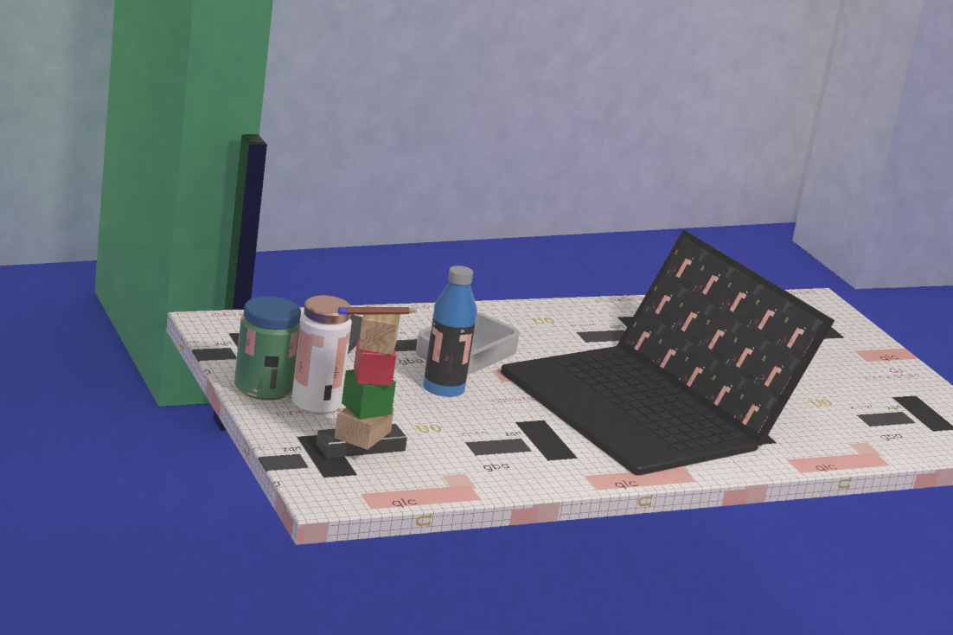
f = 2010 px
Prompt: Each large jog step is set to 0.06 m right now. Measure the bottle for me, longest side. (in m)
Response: 0.17

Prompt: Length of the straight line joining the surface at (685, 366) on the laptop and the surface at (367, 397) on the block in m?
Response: 0.51

